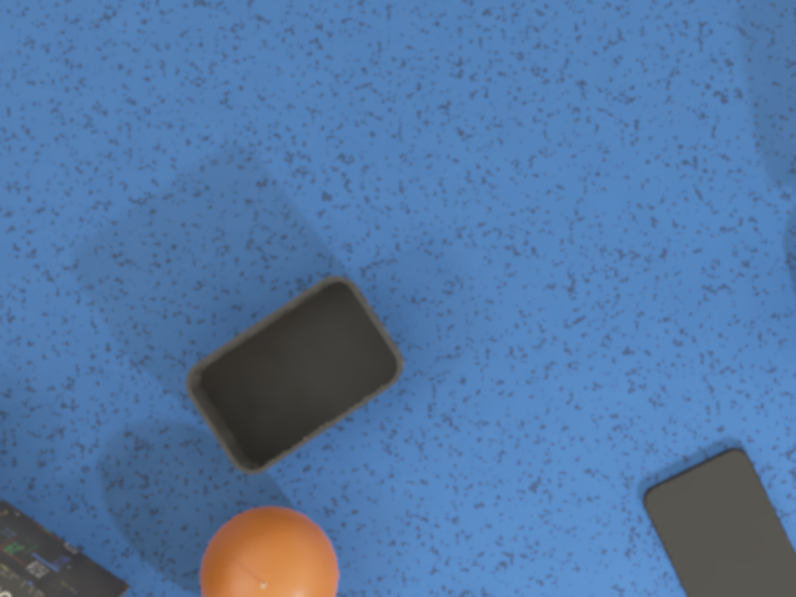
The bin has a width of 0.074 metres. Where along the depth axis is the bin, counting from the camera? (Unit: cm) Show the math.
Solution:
Physical span ≈ 7.4 cm (given)
Opposite edges: (260, 322), (329, 426)
Apparent span = sqrt((329 - 260)^2 + (426 - 322)^2) = 125 px
Focal length ≈ 2210 px
Depth = focal length * physical span / apparent span = 2210 * 7.4 / 125 = 130.8 cm
